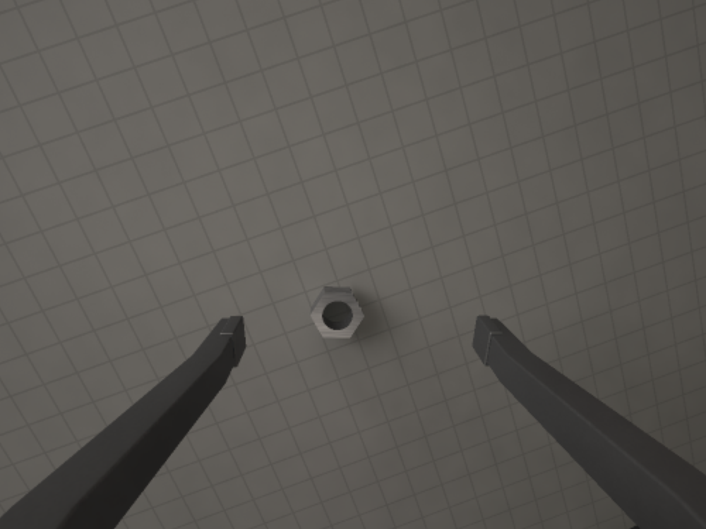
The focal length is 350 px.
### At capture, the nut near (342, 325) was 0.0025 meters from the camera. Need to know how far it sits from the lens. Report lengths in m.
About 0.196 meters, going by the photo. Is 0.0025 meters a typo?

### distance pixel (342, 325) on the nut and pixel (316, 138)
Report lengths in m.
about 0.102 meters

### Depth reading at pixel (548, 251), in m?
about 0.208 meters

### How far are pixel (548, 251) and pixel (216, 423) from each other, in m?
about 0.224 meters

